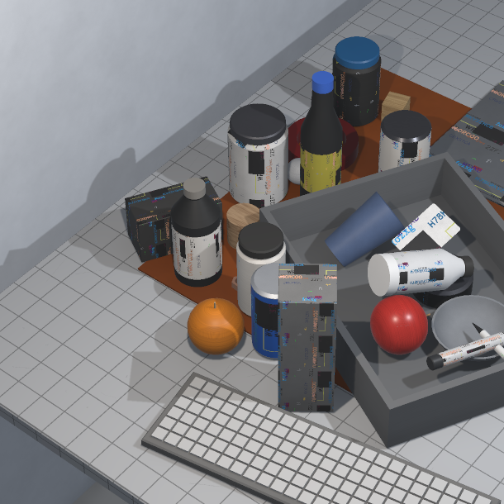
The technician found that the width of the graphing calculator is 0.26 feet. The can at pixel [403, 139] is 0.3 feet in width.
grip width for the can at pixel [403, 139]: 0.3 feet
